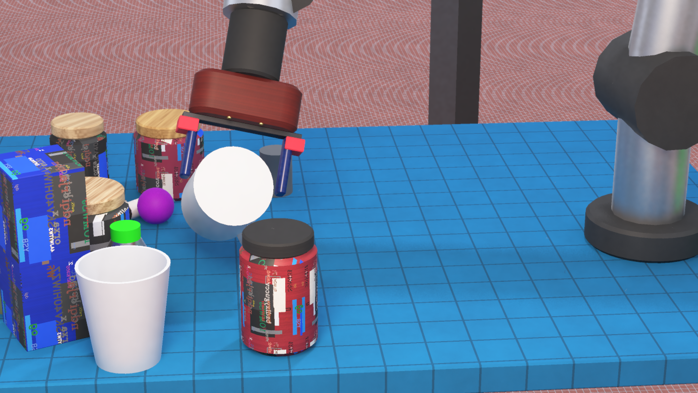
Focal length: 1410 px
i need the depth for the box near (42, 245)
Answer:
1.31 m
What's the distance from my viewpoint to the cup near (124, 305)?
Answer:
1.27 m
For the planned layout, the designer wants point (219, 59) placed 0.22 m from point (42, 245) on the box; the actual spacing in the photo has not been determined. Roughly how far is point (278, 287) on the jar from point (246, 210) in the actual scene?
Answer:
0.14 m
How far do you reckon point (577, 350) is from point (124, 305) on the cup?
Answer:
0.43 m
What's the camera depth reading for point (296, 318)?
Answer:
1.32 m
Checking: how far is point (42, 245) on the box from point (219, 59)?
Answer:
3.3 m
